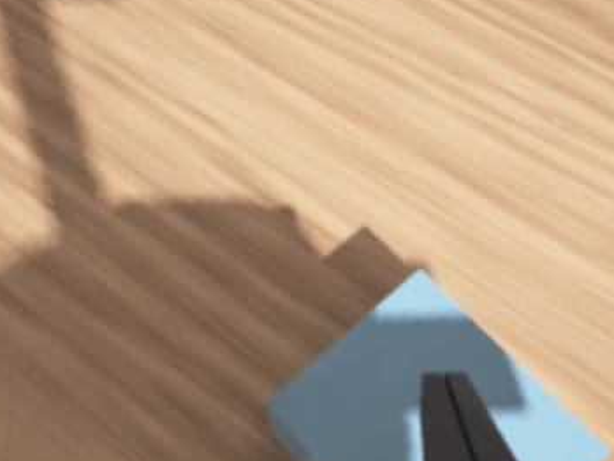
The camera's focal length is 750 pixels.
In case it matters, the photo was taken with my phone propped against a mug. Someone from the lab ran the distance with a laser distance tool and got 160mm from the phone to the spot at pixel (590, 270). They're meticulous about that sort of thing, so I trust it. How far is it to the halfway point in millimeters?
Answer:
80mm
